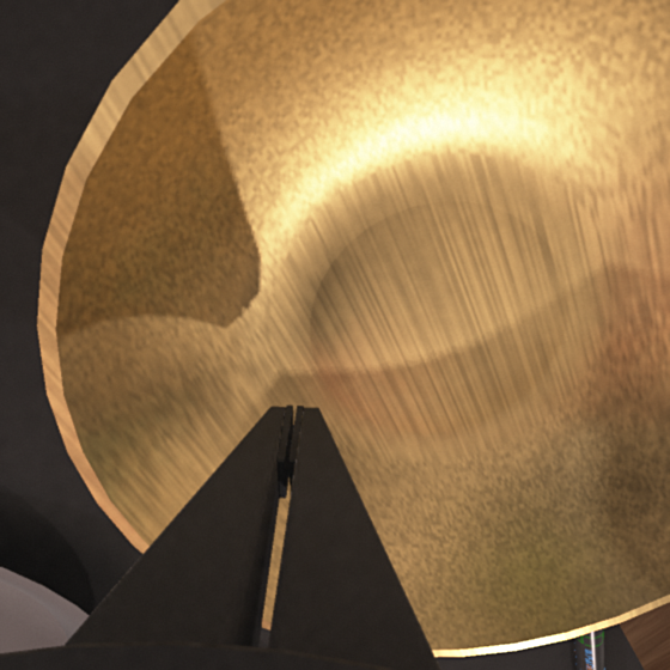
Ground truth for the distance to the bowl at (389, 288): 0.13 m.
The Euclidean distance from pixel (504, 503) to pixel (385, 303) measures 0.081 m.
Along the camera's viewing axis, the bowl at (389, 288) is 0.13 m out.
